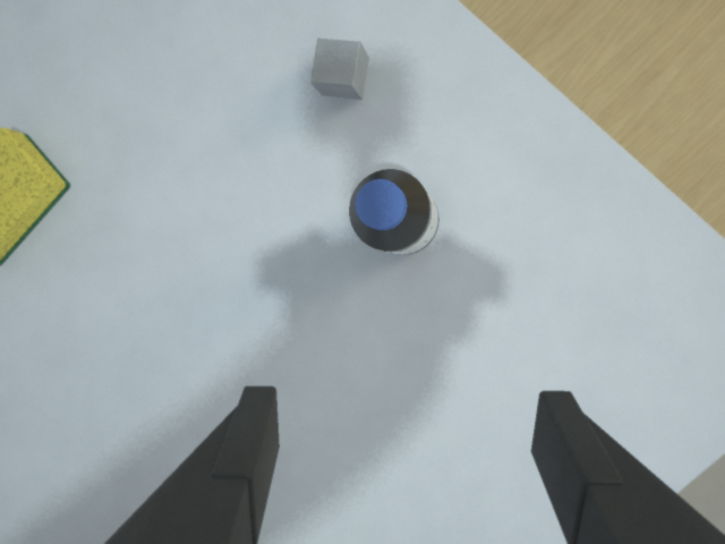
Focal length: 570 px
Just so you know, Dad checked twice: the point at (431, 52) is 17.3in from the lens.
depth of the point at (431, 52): 17.3in
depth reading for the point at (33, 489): 20.2in
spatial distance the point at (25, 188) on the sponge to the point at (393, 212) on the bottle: 13.3in
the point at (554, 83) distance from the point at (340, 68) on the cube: 31.3in
